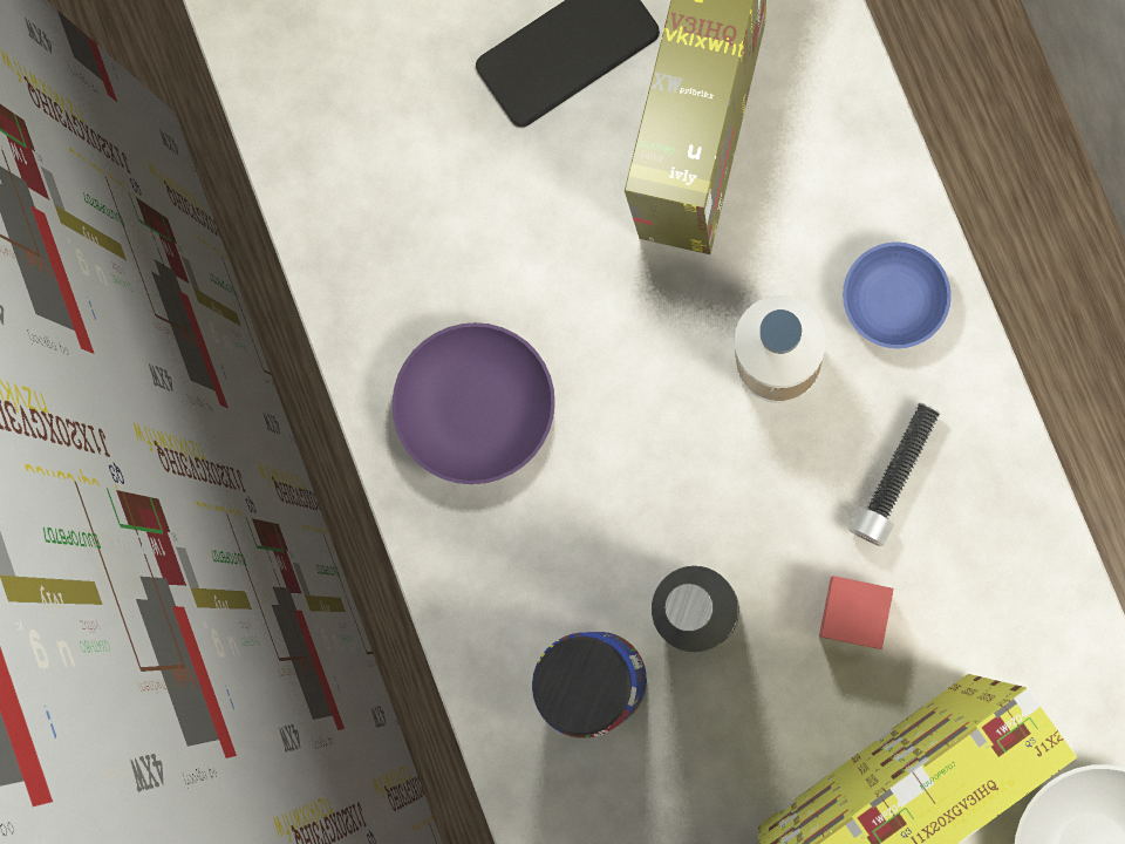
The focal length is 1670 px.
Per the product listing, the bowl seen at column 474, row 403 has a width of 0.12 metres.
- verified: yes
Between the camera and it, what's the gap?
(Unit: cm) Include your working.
Physical span = 12.0 cm (your figure)
Endpoints: (402, 368), (545, 439)
Span in the image = sqrt((545 - 402)^2 + (439 - 368)^2) = 160 px
Depth = focal length * physical span / span in the image = 1670 * 12.0 / 160 = 125.2 cm
